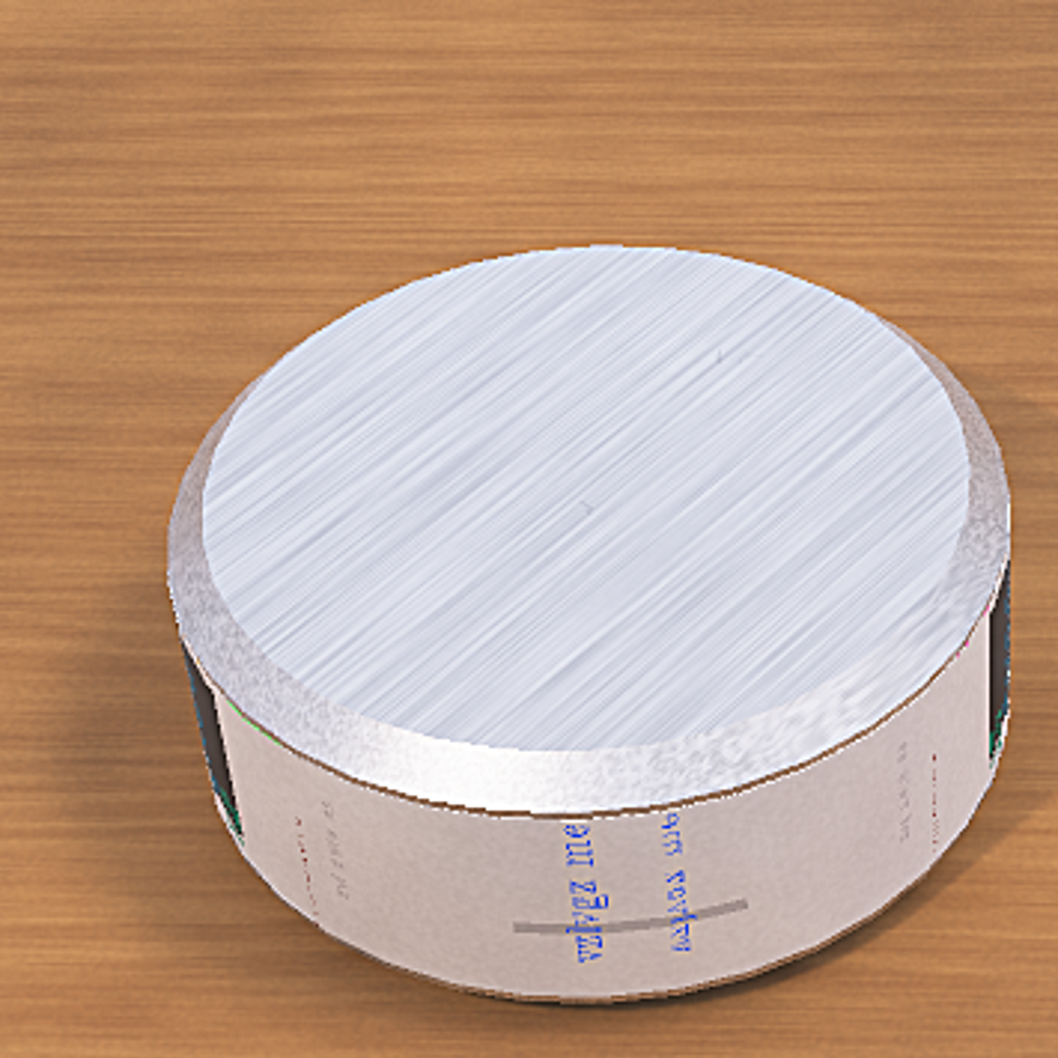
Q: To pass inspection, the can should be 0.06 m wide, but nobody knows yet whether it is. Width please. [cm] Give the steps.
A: Distance ≈ 36.4 cm
Edges: (180, 625), (1008, 625)
Size in the image = 1008 - 180 = 828 px
Focal length ≈ 3680 px
Real size = distance · size in the image / focal length = 36.4 · 828 / 3680 = 8.2 cm
